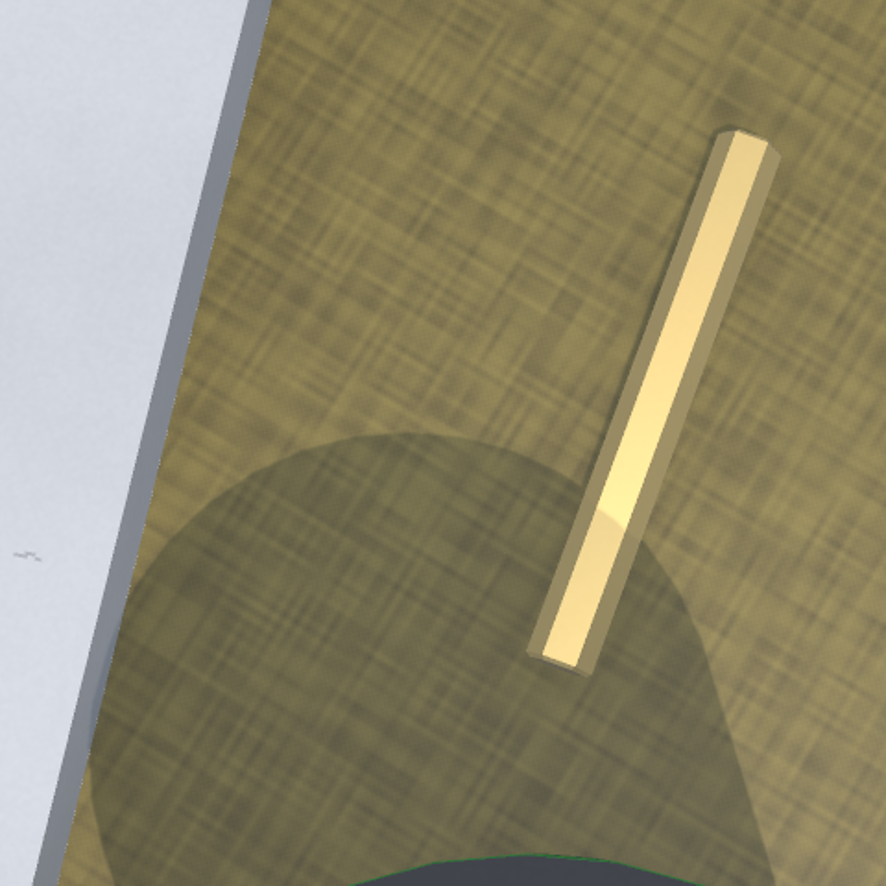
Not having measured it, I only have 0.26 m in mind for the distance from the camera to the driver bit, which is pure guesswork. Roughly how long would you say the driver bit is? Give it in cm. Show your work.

Depth ≈ 27.4 cm
Edge pixels: (557, 666), (754, 135)
Size in pixels = √((754 − 557)² + (666 − 135)²) = 566 px
Focal length ≈ 2470 px
Physical size = depth × size in pixels / focal length = 27.4 × 566 / 2470 = 6.3 cm
